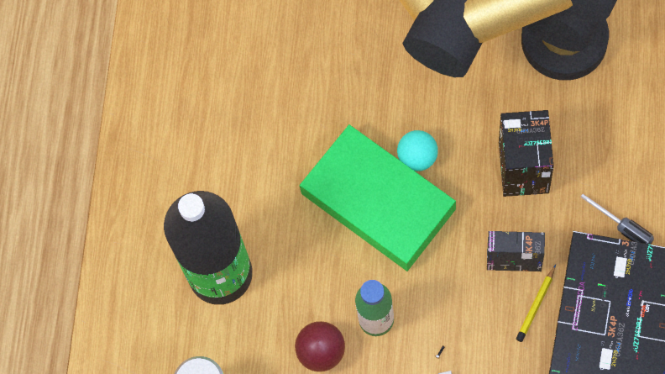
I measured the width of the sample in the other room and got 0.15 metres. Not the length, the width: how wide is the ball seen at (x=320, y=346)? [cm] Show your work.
Distance ≈ 241.1 cm
Edge pixels: (302, 363), (337, 328)
Span in the image = √((337 − 302)² + (363 − 328)²) = 49 px
Focal length ≈ 1830 px
Actual span = distance × span in the image / focal length = 241.1 × 49 / 1830 = 6.5 cm
